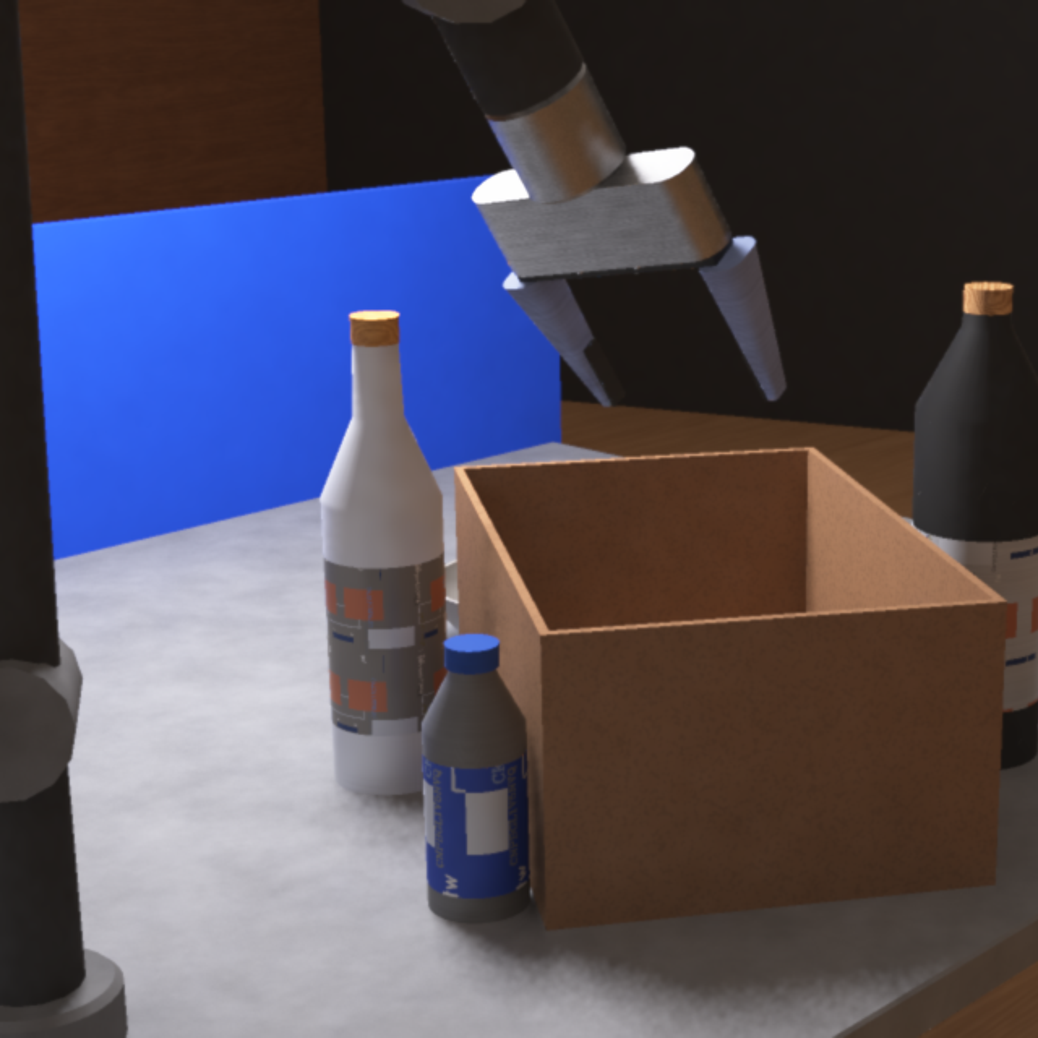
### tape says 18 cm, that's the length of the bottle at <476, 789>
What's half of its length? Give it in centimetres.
9

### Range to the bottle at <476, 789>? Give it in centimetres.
128

